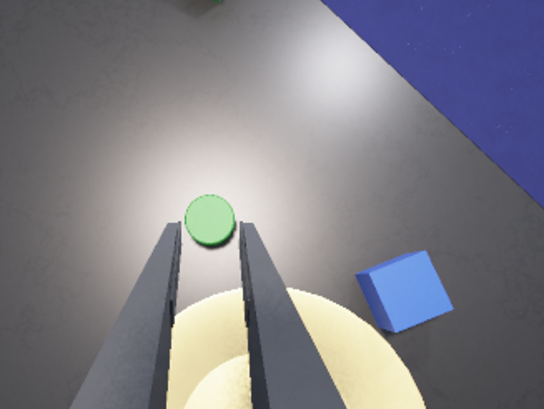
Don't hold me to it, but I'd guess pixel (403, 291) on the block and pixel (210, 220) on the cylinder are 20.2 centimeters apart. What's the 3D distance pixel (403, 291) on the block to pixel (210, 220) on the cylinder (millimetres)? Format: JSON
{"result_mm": 154}
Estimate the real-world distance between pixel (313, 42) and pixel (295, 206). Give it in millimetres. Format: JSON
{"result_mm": 152}
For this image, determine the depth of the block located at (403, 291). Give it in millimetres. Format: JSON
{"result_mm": 365}
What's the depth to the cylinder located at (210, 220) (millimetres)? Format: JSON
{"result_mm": 385}
